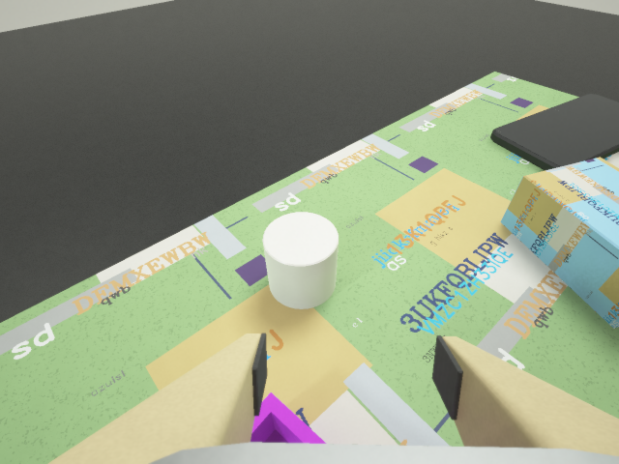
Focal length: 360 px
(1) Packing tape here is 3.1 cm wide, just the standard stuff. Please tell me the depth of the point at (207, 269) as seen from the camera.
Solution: 20.6 cm
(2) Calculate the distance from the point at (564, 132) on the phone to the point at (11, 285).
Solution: 153.5 cm
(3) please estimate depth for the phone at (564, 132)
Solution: 29.3 cm
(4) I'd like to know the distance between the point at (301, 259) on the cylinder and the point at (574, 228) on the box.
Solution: 14 cm
